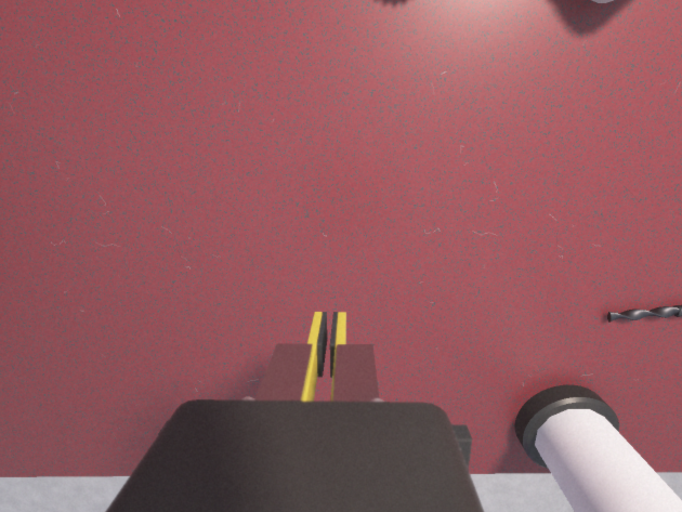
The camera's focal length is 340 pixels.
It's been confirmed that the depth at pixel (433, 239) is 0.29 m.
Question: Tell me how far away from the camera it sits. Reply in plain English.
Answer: The depth is 0.29 m.

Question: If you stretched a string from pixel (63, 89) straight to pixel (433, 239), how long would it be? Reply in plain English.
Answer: 0.314 m

